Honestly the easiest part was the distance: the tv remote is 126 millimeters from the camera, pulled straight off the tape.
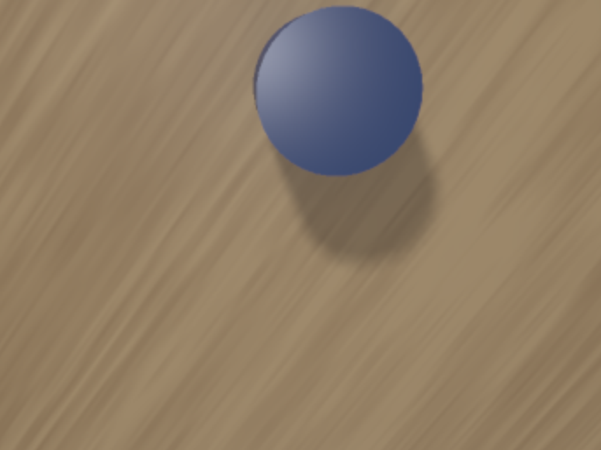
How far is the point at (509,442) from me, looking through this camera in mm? About 223 millimeters.
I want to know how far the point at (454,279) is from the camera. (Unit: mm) About 207 millimeters.
